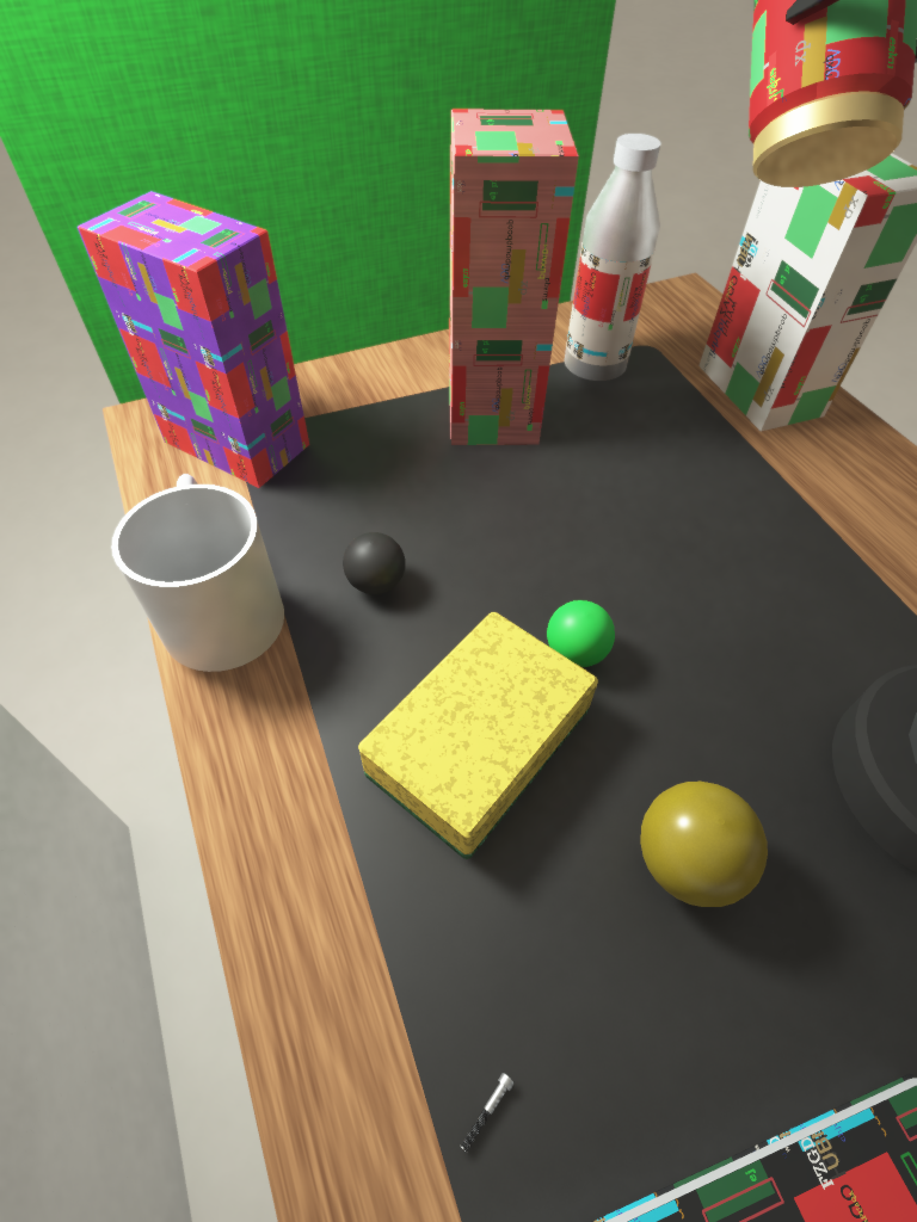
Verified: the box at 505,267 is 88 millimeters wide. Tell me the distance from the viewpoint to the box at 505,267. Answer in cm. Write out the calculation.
Real size ≈ 8.8 cm (as stated)
Edges: (451, 277), (562, 277)
Size in the image = 562 - 451 = 111 px
Focal length ≈ 690 px
Depth = focal length × real size / size in the image = 690 × 8.8 / 111 = 54.7 cm
